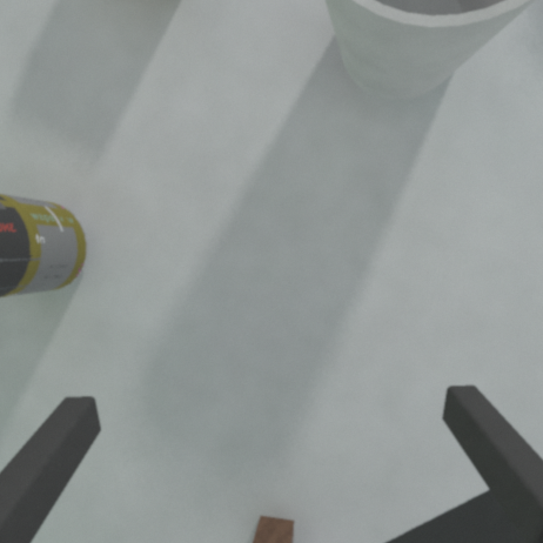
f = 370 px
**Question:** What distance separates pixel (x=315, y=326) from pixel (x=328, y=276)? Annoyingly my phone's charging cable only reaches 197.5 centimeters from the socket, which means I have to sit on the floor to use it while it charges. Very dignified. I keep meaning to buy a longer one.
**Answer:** About 2.9 centimeters

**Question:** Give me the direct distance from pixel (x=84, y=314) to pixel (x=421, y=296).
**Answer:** About 19.9 centimeters

